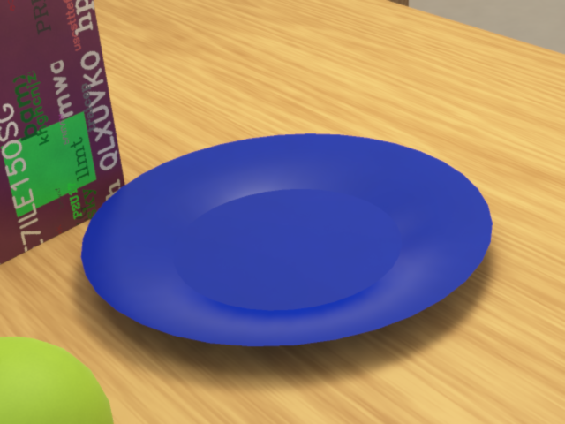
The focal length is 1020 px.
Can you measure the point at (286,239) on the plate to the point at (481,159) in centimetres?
About 13.4 centimeters
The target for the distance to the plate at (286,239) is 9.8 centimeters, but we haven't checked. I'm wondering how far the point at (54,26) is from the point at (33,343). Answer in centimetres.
About 19.7 centimeters
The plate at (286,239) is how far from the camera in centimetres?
About 49.7 centimeters
